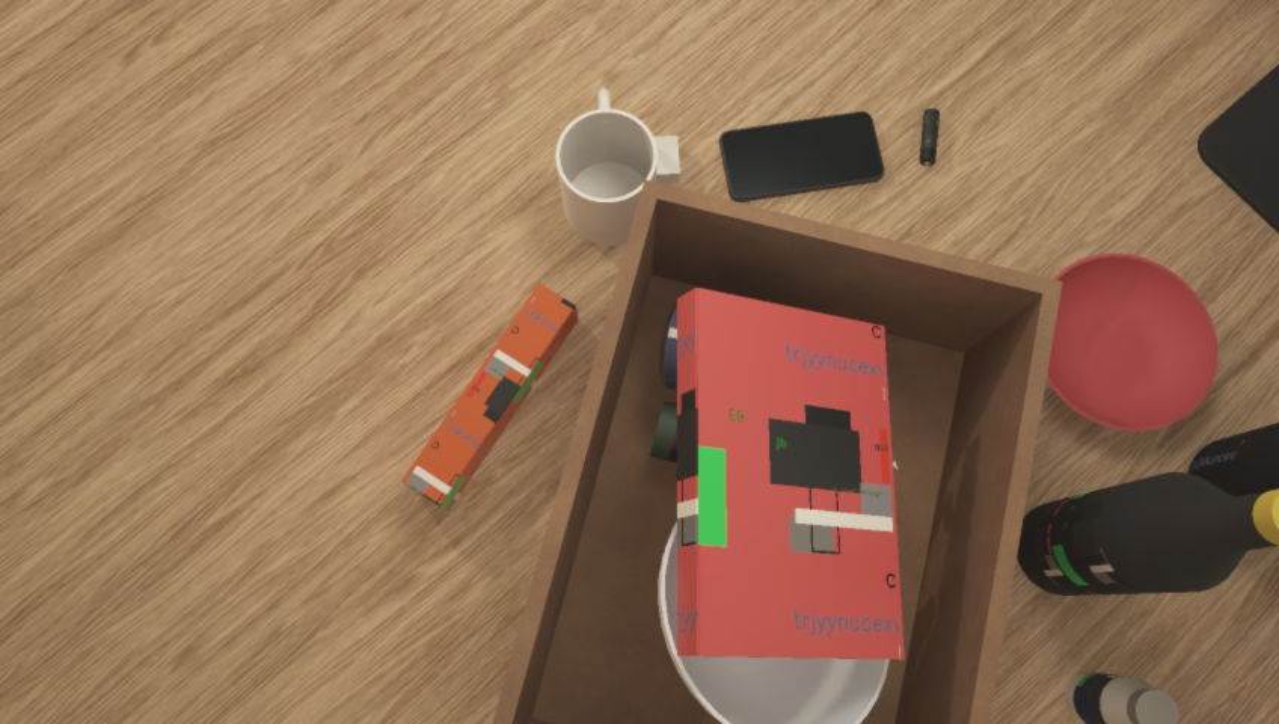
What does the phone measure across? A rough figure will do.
7 centimeters

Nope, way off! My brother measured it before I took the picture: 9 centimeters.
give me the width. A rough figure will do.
9 centimeters

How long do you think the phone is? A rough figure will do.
19 centimeters

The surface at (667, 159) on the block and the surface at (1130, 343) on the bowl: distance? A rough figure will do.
58 centimeters

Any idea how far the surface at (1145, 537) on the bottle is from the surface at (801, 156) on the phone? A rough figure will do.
58 centimeters

